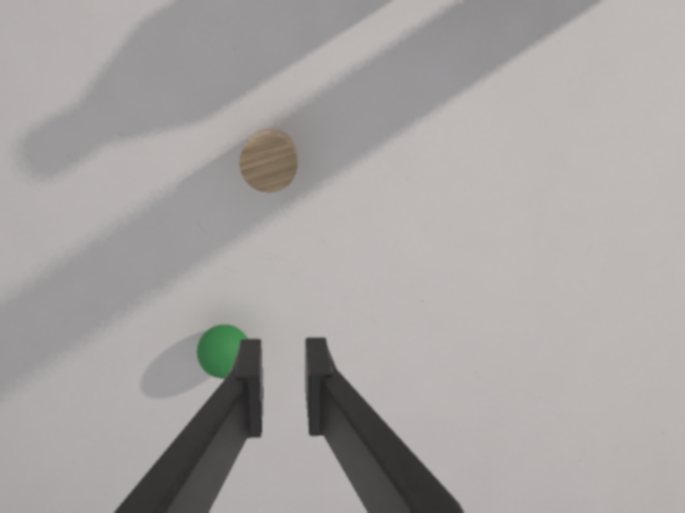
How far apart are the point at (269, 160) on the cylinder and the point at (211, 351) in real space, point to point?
15 centimeters.
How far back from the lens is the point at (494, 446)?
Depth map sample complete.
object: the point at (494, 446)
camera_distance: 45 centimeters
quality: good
45 centimeters.
